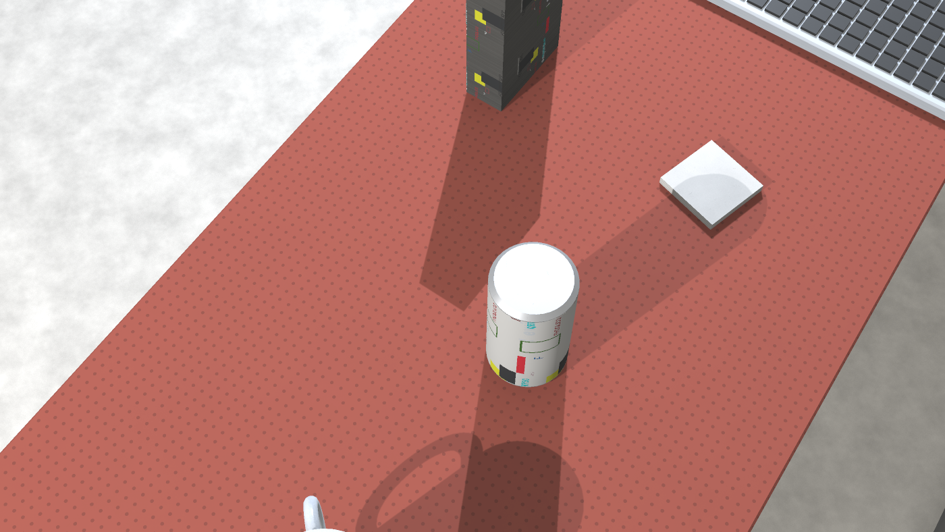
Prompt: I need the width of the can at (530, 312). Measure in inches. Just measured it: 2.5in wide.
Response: 2.5in

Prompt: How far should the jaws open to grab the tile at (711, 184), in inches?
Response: approx. 2.5in

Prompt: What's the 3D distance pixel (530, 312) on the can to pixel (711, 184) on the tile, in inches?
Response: approx. 10.8in

